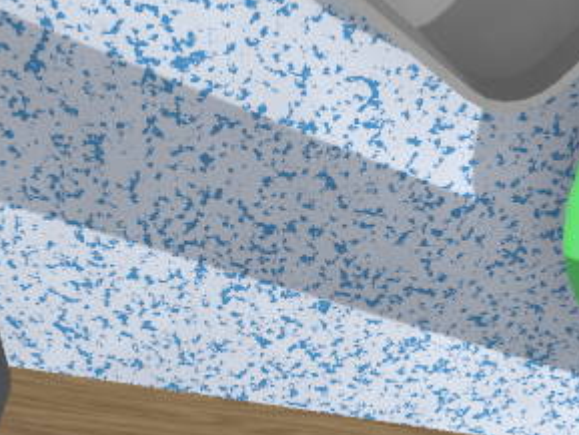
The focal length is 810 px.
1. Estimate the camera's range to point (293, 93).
approx. 287 millimeters
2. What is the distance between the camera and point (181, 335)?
approx. 354 millimeters
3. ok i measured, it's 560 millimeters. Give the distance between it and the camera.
560 millimeters
